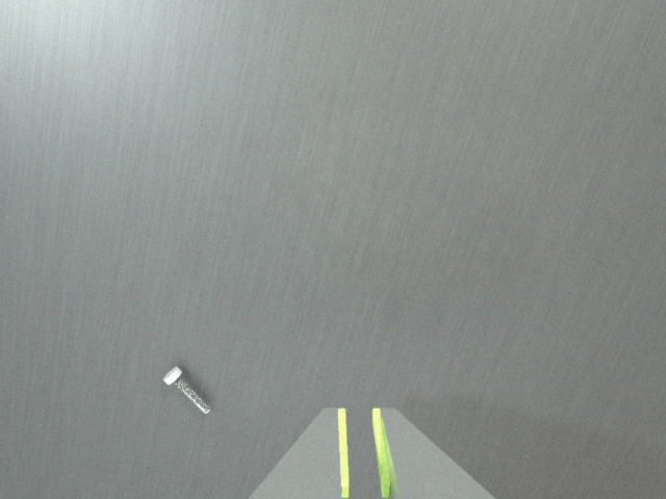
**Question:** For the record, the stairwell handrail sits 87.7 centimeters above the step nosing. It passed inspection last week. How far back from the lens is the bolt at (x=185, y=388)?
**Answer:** 20.9 centimeters.

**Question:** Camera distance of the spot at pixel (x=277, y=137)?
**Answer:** 18.3 centimeters.

